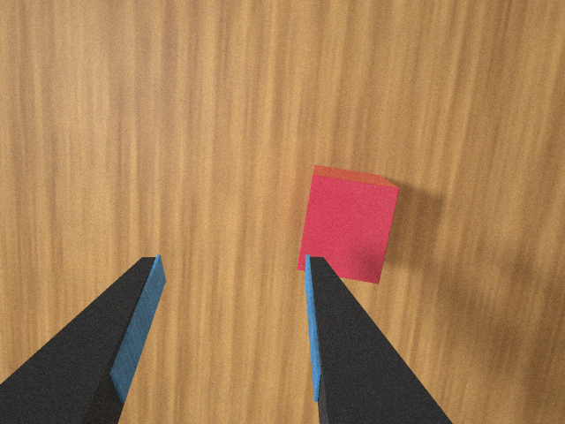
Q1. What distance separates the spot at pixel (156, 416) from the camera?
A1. 26.3 centimetres.

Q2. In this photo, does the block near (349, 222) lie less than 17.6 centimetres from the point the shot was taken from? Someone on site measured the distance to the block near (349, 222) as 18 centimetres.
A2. No.

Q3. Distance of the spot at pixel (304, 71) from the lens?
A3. 22.8 centimetres.

